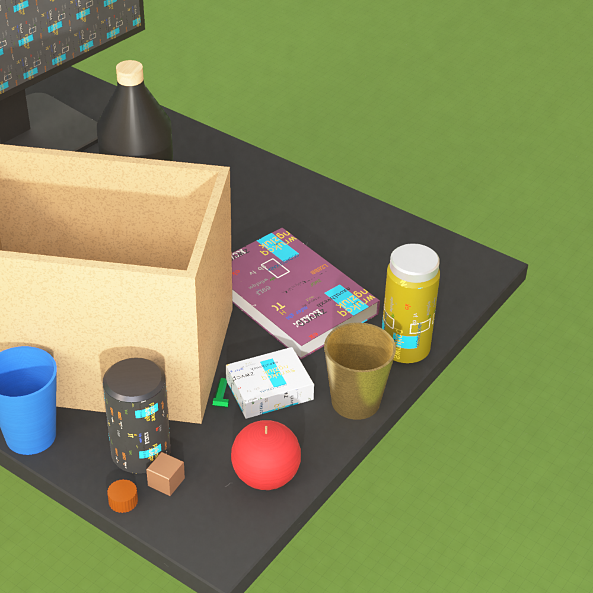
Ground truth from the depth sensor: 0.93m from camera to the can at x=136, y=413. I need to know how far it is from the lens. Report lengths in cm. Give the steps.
Distance from the camera ≈ 93.0 cm, as given
So the depth is 93.0 cm.
